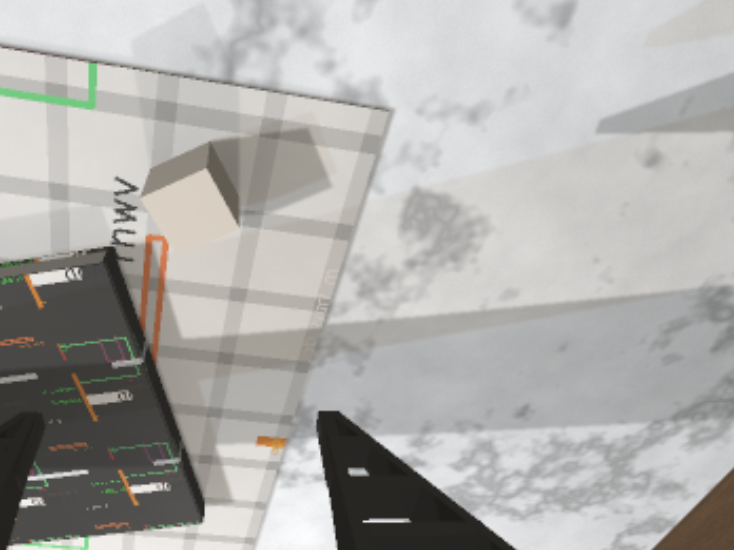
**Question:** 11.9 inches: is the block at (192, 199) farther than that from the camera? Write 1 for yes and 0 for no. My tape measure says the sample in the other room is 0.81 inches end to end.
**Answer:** 0

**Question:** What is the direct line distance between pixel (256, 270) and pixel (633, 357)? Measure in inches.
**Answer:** ~9.4 inches

